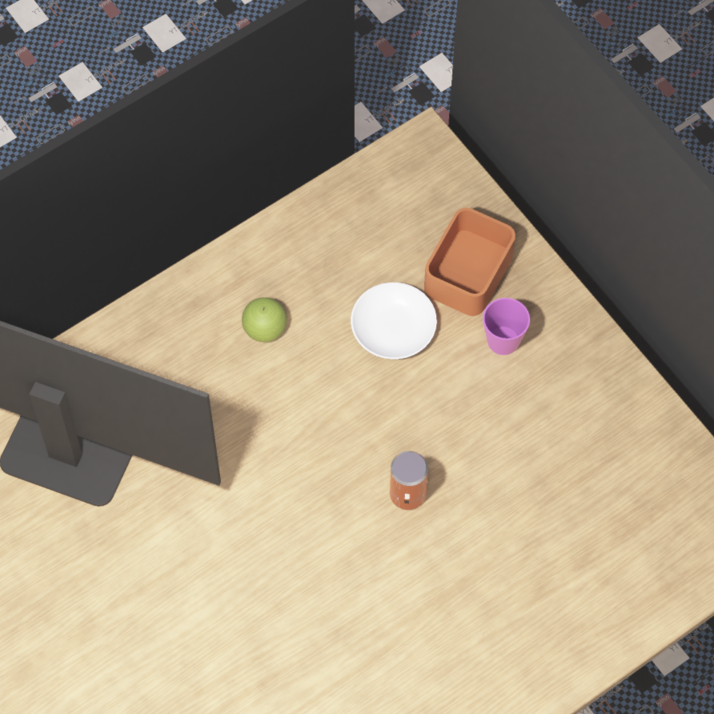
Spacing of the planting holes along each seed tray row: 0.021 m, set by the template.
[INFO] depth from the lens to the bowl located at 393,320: 4.2 m.
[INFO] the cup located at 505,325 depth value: 4.1 m.
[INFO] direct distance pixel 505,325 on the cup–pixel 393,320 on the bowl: 0.2 m.
